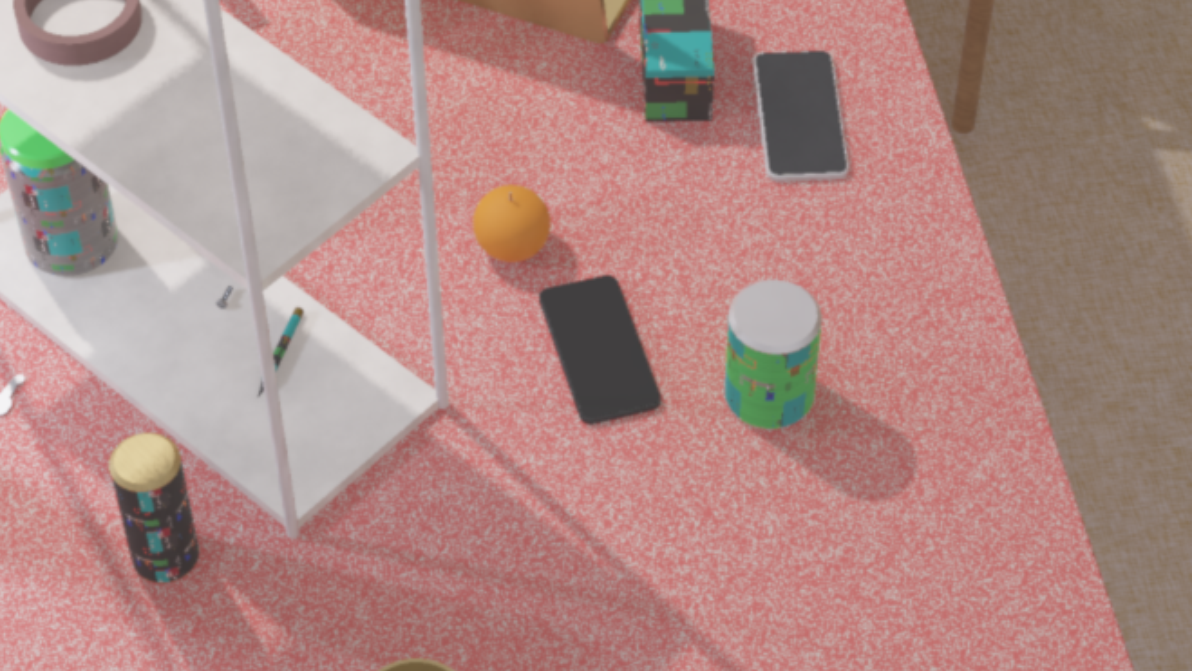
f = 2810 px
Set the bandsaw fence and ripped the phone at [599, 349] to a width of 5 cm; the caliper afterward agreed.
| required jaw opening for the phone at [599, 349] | 5 cm |
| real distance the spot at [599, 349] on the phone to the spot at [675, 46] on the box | 23 cm |
